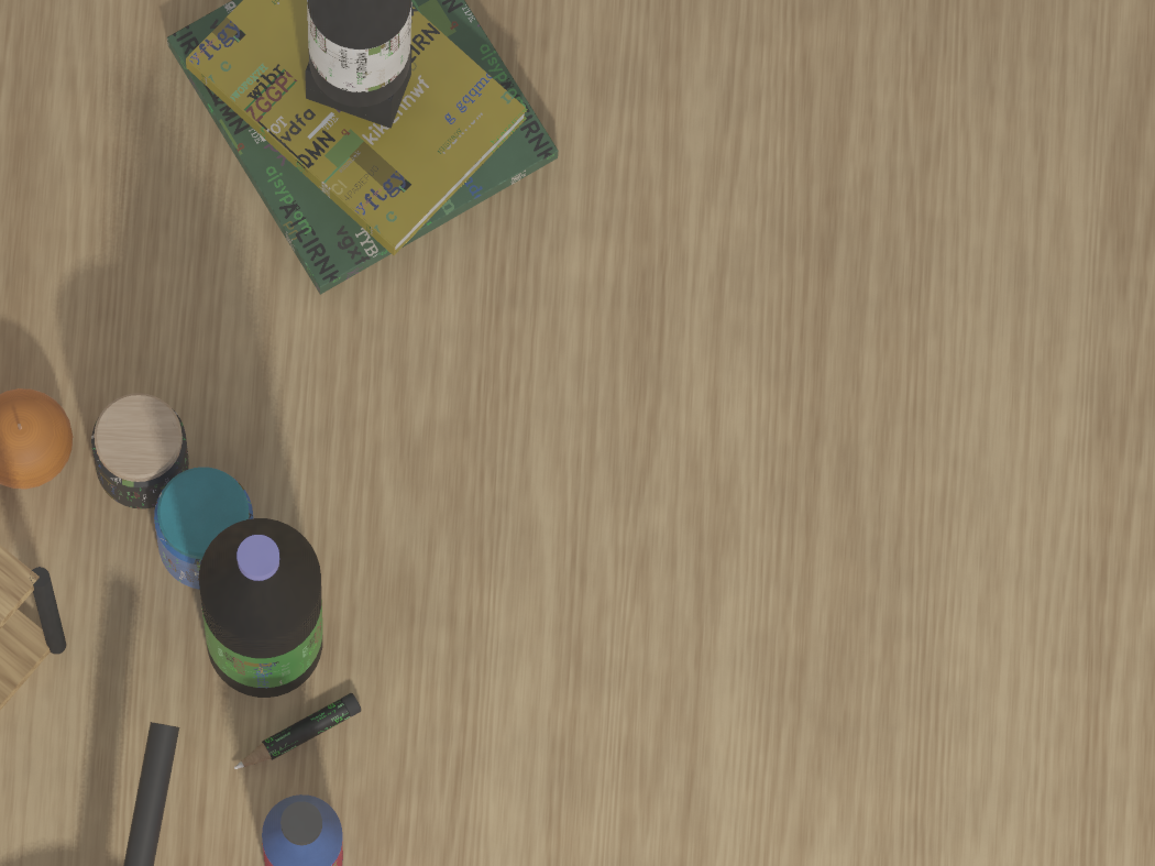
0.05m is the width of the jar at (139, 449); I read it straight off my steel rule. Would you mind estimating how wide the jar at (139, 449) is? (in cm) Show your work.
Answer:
Real size ≈ 5.0 cm (as stated)
So the width is 5.0 cm.
